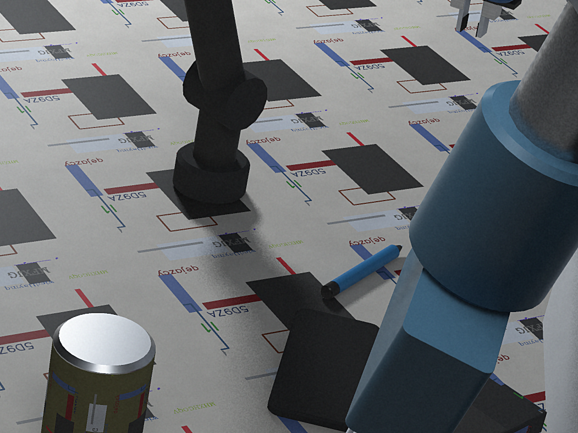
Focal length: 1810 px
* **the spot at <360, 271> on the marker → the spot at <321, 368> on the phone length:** 6.4 inches
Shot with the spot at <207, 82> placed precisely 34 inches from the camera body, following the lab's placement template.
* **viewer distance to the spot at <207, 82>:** 34 inches
